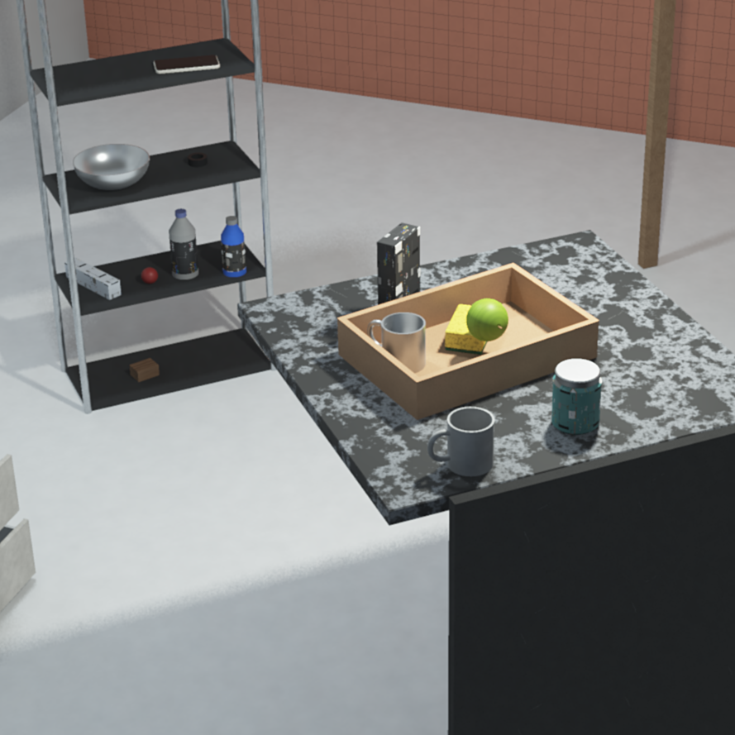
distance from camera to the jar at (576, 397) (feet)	9.9
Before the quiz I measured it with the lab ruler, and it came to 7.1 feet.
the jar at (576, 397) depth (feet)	7.1
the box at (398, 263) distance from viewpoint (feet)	7.8
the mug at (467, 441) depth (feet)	6.9
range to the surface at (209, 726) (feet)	8.9
